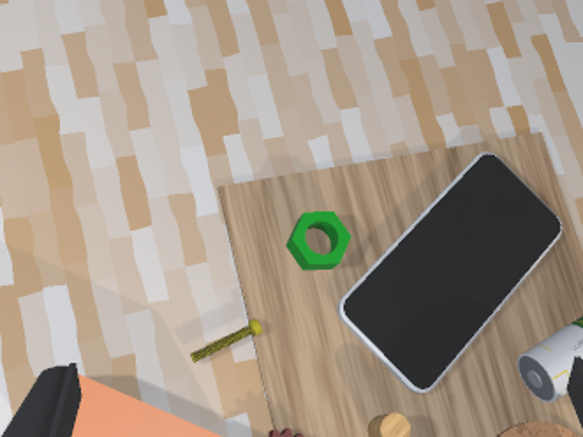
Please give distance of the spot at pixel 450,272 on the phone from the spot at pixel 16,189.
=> ~26.4 centimeters.
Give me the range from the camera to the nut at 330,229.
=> ~50.6 centimeters.
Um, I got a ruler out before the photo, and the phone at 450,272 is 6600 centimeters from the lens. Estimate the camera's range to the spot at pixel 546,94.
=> ~58.5 centimeters.
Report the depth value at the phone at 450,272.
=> 6600 centimeters can't be right. It looks like about 51.8 centimeters.
